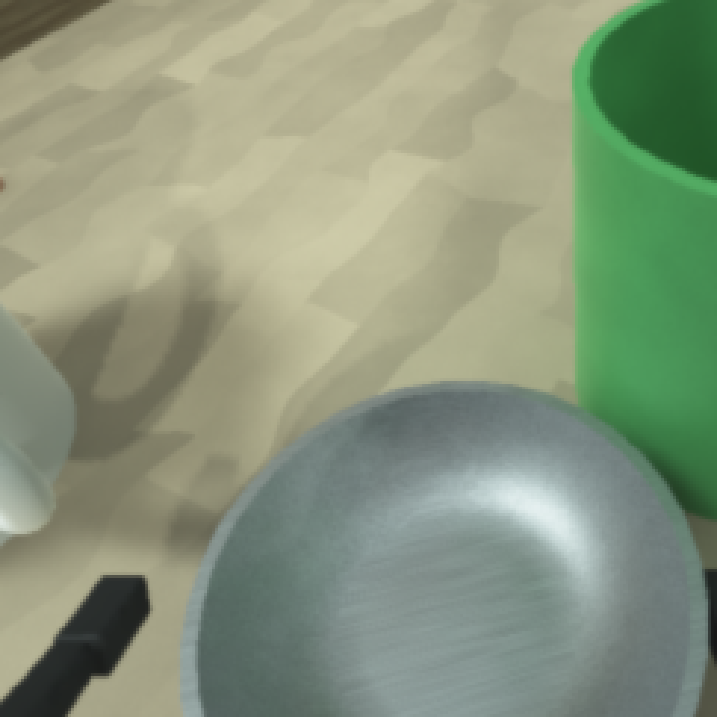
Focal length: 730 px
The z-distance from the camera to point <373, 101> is 30.3cm.
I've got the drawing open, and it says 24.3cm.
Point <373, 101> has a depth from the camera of 24.3cm.
